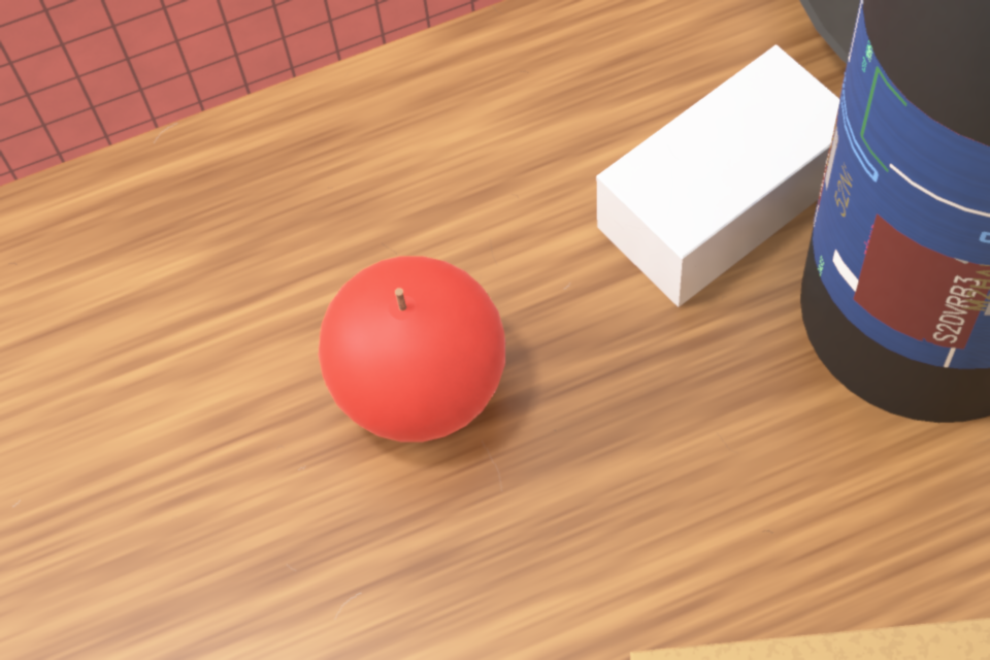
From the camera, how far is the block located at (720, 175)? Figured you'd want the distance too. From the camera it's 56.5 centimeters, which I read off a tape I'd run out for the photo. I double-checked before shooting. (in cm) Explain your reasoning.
Distance = 56.5 cm (given)
Answer: 56.5 cm
